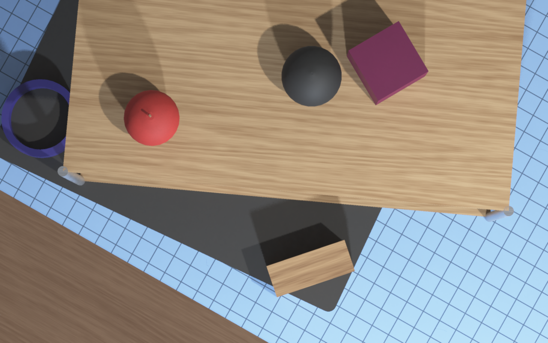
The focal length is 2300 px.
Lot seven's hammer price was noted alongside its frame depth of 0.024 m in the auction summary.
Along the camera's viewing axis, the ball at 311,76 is 2.5 m out.
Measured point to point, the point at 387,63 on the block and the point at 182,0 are 0.25 m apart.
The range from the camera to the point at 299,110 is 2.56 m.
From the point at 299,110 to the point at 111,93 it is 0.21 m.
